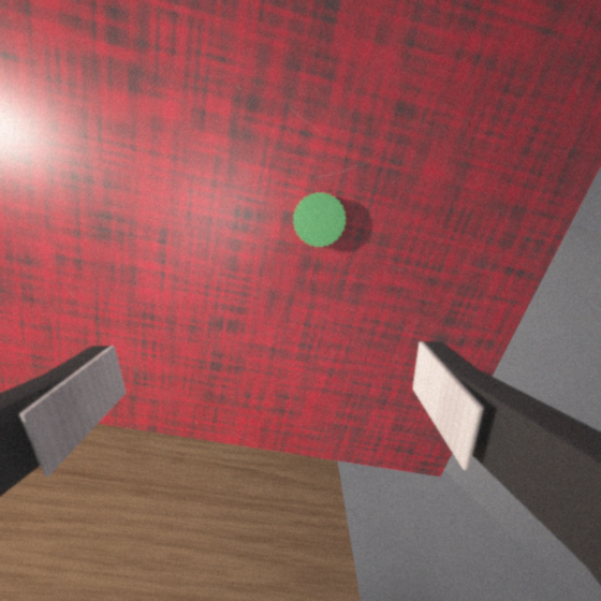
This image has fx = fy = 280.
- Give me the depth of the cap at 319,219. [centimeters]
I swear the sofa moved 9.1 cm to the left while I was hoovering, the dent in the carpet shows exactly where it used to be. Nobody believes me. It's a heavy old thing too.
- Approximately 19 cm.
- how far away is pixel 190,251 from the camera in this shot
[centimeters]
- Approximately 21 cm.
